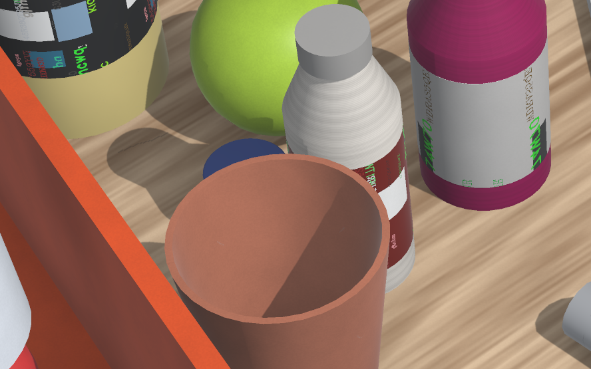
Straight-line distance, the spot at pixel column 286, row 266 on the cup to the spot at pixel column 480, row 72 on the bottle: 4.5 inches.
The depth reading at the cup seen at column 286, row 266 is 39.4 inches.
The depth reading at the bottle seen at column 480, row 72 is 39.7 inches.
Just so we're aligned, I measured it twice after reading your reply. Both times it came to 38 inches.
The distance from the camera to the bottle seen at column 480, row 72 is 38 inches.
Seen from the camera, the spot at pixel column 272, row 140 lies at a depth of 42 inches.
